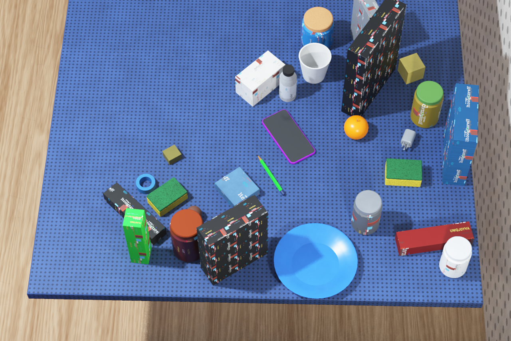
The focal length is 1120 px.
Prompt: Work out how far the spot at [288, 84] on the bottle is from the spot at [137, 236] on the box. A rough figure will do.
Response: 0.6 metres.

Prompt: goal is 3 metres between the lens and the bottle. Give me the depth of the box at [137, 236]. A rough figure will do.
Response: 2.6 metres.

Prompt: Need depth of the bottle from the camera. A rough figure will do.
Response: 2.9 metres.

